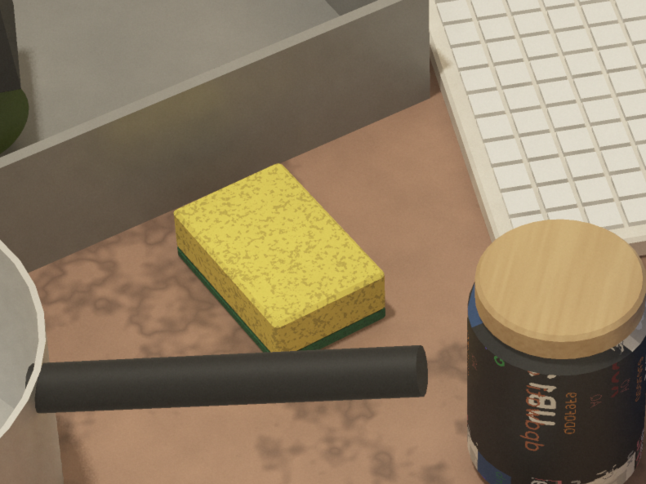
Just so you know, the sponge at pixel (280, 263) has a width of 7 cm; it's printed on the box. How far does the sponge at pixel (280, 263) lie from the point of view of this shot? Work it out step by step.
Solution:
Actual size ~ 7.0 cm (your figure)
Edges: (227, 309), (332, 217)
Apparent size = sqrt((332 - 227)**2 + (309 - 217)**2) = 140 px
Focal length ~ 2810 px
Depth = focal length * actual size / apparent size = 2810 * 7.0 / 140 = 140.5 cm
